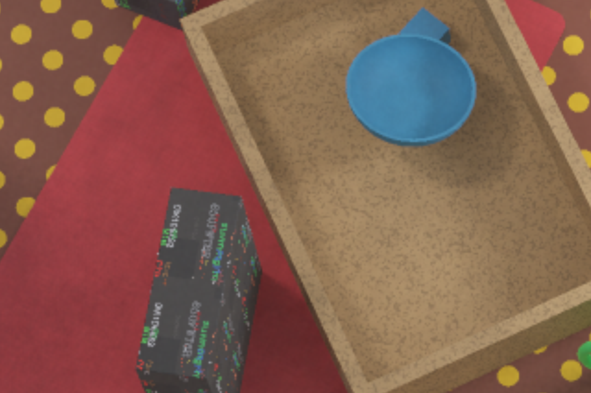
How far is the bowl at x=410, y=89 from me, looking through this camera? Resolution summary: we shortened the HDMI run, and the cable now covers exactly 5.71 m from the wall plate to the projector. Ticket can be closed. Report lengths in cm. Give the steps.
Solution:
Actual size ≈ 11.0 cm
Edges: (349, 69), (470, 110)
Size in the image = sqrt((470 - 349)^2 + (110 - 69)^2) = 128 px
Focal length ≈ 3690 px
Distance = focal length * actual size / size in the image = 3690 * 11.0 / 128 = 317.1 cm
